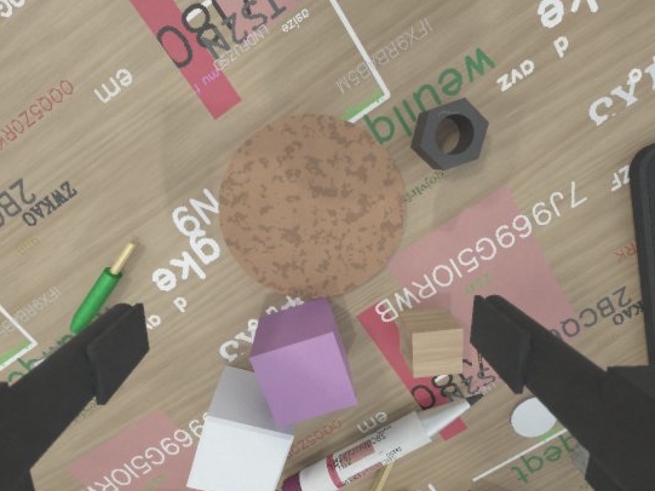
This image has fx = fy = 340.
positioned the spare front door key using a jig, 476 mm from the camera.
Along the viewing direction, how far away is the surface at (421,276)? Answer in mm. 174
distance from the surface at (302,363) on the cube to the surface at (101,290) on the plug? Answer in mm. 99
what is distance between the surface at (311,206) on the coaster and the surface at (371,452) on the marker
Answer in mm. 132
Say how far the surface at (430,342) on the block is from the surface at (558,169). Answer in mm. 101
